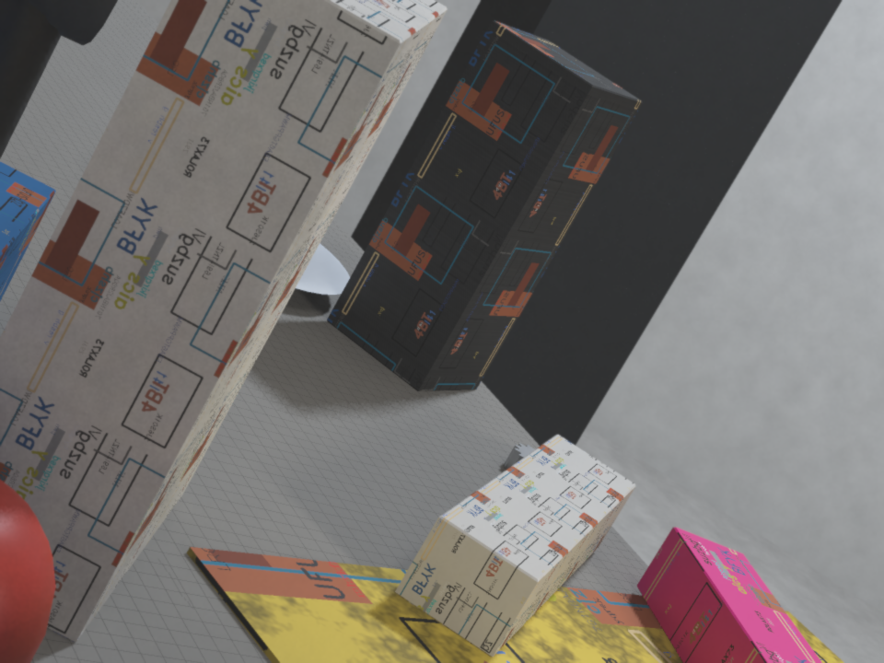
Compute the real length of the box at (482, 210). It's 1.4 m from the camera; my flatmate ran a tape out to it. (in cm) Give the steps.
Distance ~ 140.0 cm (from the question)
Opposite edges: (389, 369), (571, 55)
Apparent span = sqrt((571 - 389)**2 + (369 - 55)**2) = 363 px
Focal length ~ 1810 px
Actual span = distance * apparent span / focal length = 140.0 * 363 / 1810 = 28.1 cm
